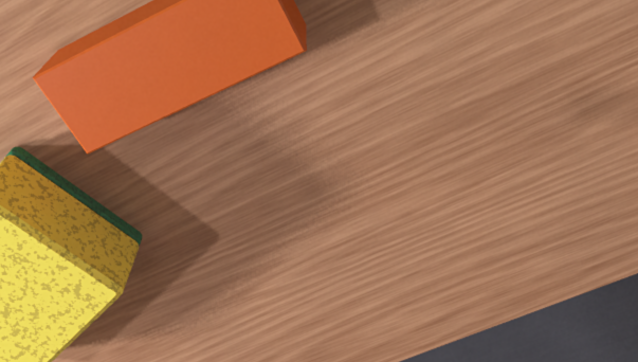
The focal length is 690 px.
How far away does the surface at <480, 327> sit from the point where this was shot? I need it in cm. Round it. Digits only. 31
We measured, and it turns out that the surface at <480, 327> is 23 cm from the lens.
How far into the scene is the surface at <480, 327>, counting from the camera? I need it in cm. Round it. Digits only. 23
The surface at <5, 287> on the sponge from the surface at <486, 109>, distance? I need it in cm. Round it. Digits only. 14
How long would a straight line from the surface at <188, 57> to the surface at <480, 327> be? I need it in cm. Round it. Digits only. 13
